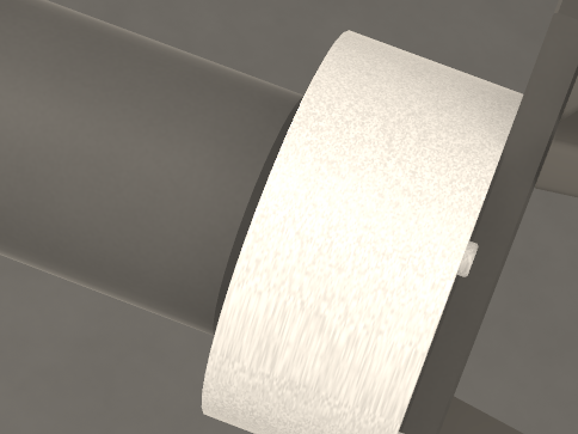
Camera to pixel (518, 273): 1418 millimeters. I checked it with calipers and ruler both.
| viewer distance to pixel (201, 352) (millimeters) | 1308 |
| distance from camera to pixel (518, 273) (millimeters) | 1418 |
